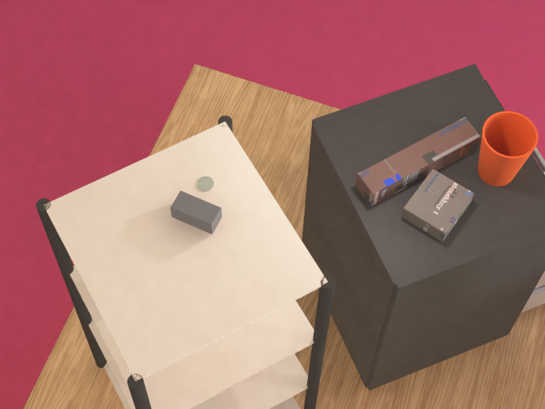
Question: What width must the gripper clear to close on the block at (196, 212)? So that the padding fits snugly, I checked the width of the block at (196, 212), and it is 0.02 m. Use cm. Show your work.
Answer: Real span = 2.0 cm (your figure)
There's nothing to calculate: the width is 2.0 cm.
